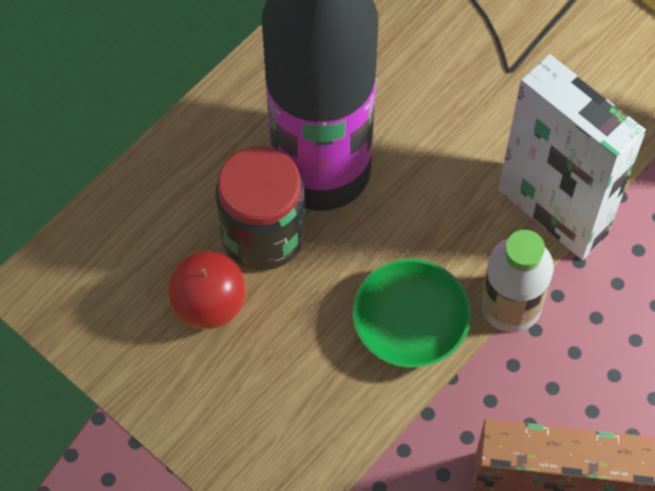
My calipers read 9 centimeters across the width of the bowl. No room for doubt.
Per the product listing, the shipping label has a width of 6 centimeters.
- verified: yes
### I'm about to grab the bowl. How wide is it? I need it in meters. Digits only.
0.09

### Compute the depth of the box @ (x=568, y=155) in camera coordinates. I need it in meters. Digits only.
1.19

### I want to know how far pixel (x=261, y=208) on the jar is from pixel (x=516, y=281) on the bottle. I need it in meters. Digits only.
0.2

